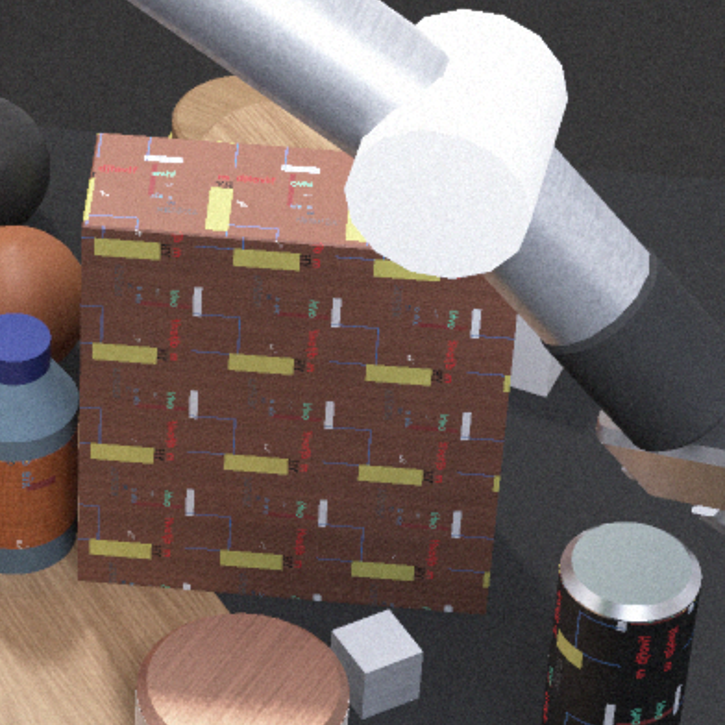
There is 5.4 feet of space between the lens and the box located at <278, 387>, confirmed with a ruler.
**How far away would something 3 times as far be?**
16.2 feet

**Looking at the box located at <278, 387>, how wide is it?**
approx. 0.6 feet

